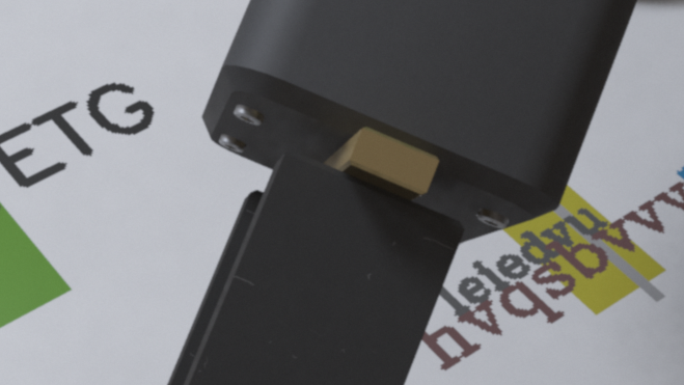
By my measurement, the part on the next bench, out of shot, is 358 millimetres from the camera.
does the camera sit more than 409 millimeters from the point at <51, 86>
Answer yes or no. yes
